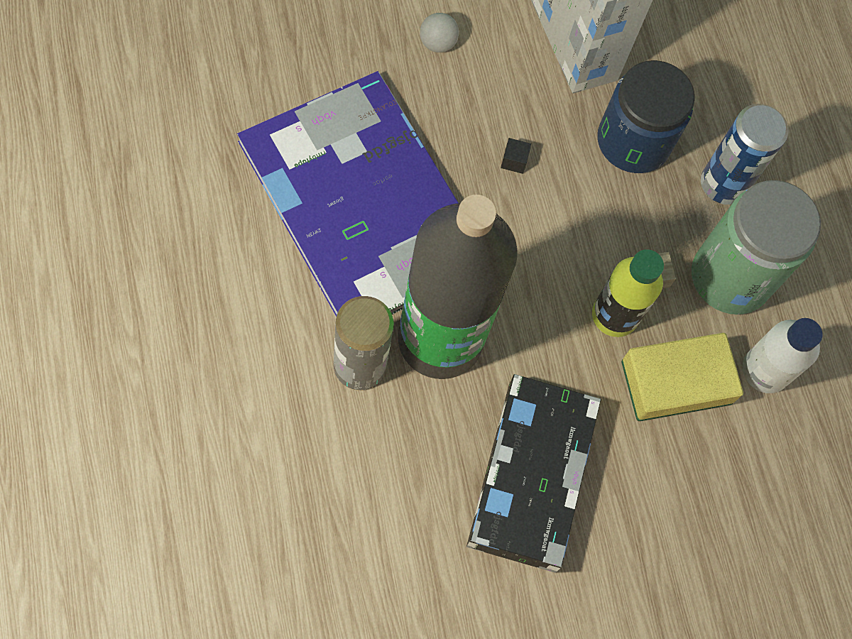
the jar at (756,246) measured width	8.5 cm
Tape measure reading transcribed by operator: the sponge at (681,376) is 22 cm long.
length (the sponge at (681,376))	22 cm
